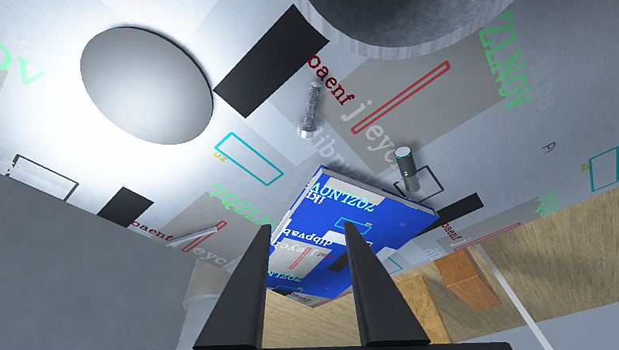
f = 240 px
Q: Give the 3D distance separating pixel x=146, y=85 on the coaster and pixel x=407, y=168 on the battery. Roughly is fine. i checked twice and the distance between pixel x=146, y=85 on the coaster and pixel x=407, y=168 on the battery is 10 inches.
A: Taking depth into account, pixel x=146, y=85 on the coaster and pixel x=407, y=168 on the battery are 10 inches apart.
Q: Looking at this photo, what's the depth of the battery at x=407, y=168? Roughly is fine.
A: The depth of the battery at x=407, y=168 is 10 inches.
